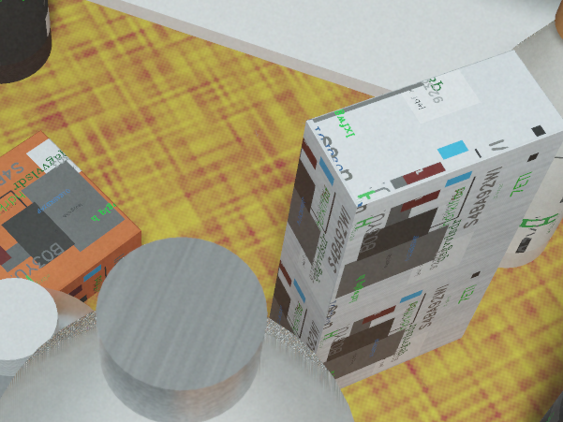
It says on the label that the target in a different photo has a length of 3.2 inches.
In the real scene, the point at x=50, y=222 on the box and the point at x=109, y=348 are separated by 13.6 inches, point to point.
